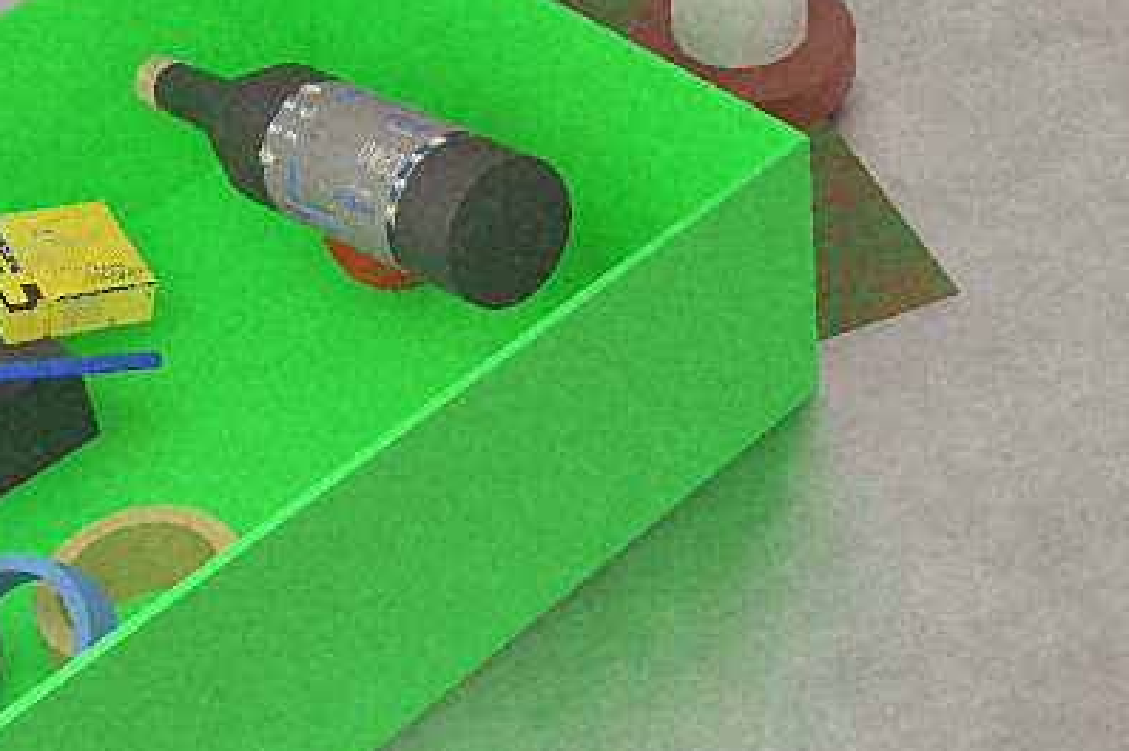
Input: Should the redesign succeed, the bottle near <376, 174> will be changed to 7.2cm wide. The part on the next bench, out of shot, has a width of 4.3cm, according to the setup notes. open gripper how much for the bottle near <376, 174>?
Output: 7.1cm
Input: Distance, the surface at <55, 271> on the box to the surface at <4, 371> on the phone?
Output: 16.8cm
